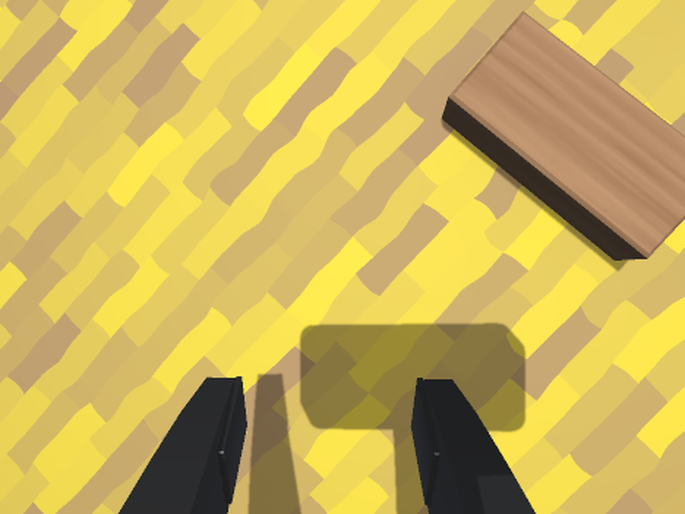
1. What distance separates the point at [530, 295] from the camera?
about 6 inches
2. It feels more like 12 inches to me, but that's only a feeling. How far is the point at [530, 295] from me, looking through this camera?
about 6 inches
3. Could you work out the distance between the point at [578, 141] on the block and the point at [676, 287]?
about 2 inches
